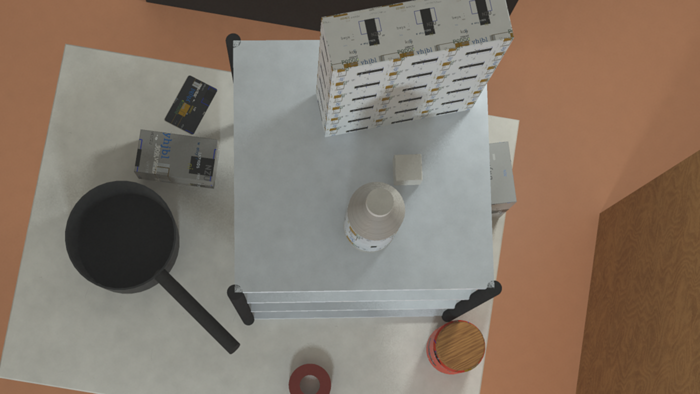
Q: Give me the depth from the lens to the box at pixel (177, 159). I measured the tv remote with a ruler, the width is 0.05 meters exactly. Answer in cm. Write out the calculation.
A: Physical size ≈ 7.8 cm
Opposite edges: (173, 183), (180, 134)
Size in pixels = √((180 − 173)² + (183 − 134)²) = 49 px
Focal length ≈ 1330 px
Distance = focal length × physical size ÷ size in pixels = 1330 × 7.8 ÷ 49 = 211.7 cm
